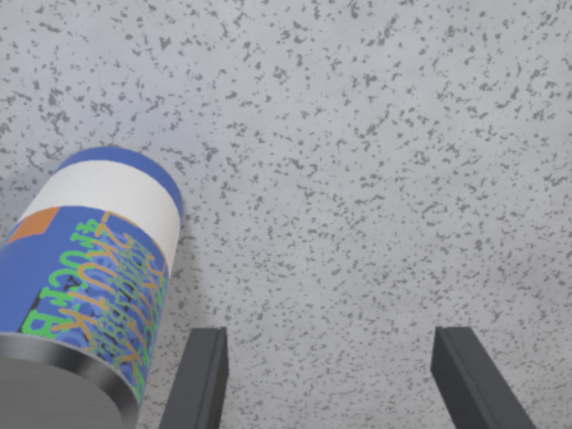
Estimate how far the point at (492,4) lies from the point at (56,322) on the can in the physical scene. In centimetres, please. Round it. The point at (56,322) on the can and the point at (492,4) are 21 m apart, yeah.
I think there's been a mix-up: it looks like 21 centimetres, not 21 m.

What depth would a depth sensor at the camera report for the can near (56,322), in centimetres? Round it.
The can near (56,322) sits about 13 centimetres away.

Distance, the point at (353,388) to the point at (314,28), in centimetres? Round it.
26 centimetres or so.

